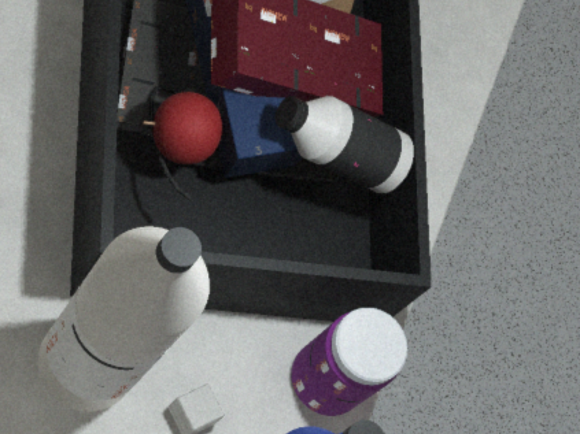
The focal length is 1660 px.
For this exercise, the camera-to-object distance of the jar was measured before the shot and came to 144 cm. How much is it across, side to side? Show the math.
Depth = 144.0 cm, as given
Opposite edges: (326, 329), (372, 394)
Size in the image = √((372 - 326)² + (394 - 329)²) = 80 px
Actual size = depth × size in the image / focal length = 144.0 × 80 / 1660 = 6.9 cm
